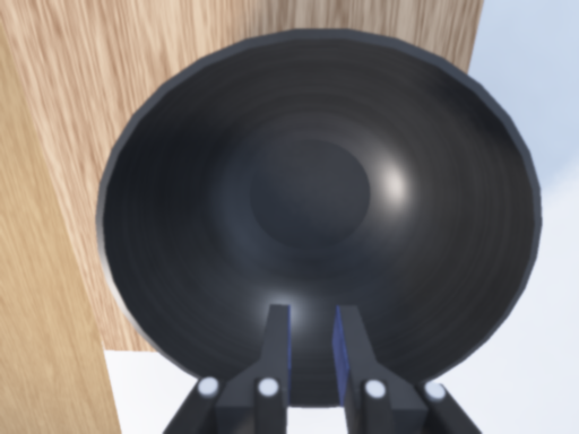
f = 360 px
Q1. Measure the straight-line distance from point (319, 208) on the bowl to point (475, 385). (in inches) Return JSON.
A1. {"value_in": 8.6}

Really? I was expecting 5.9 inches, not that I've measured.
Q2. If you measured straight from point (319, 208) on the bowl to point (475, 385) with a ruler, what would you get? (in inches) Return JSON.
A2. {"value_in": 8.6}

